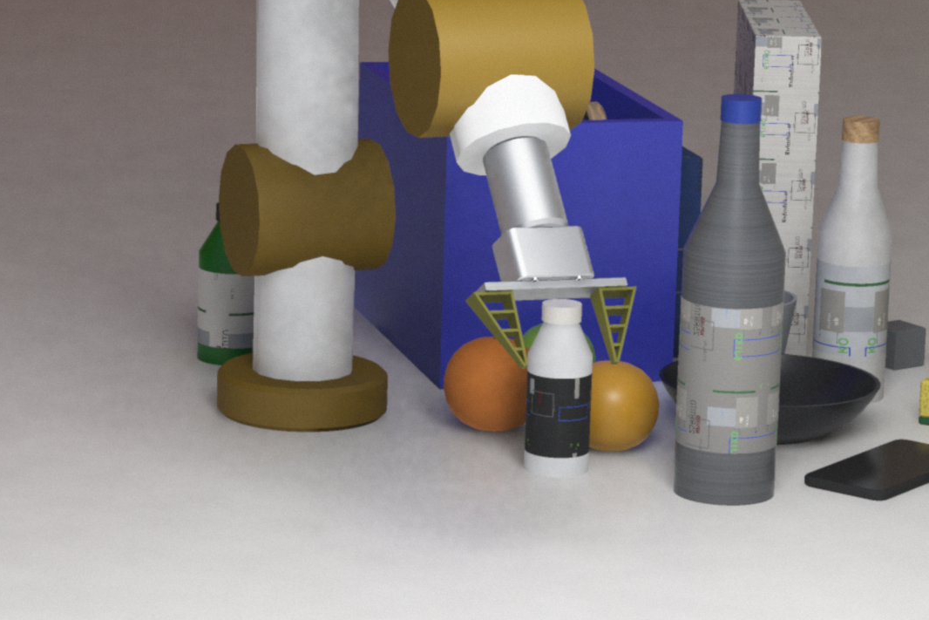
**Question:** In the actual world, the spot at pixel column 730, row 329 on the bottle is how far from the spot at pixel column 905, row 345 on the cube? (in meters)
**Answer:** 0.49 m

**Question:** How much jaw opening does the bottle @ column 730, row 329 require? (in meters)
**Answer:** 0.07 m

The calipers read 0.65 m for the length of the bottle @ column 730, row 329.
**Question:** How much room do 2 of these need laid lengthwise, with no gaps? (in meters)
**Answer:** 1.3 m

